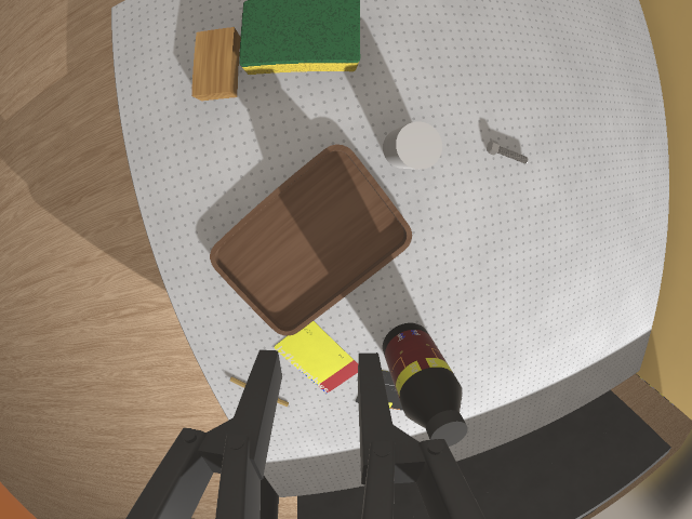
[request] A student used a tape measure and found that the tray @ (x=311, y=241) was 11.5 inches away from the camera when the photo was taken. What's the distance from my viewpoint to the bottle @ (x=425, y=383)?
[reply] Approx. 9.3 inches.
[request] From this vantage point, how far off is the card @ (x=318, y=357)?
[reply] Approx. 13 inches.
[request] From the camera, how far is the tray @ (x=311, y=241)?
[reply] 11.5 inches.
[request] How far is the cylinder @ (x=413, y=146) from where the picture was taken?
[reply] Approx. 9 inches.
